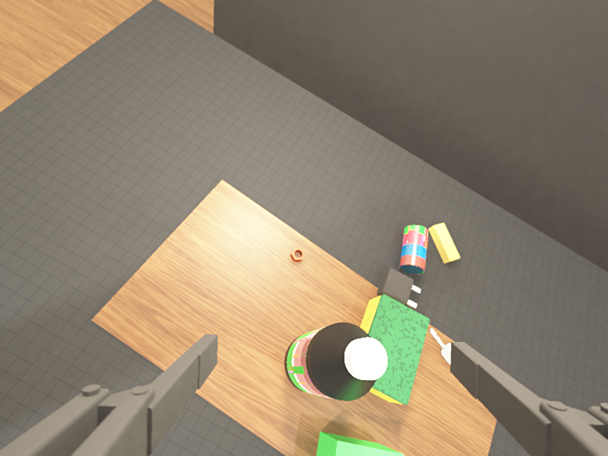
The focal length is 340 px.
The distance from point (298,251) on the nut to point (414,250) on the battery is 6.2 inches.
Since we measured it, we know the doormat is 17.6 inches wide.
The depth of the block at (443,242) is 19.4 inches.
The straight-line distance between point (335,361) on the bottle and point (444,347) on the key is 9.4 inches.
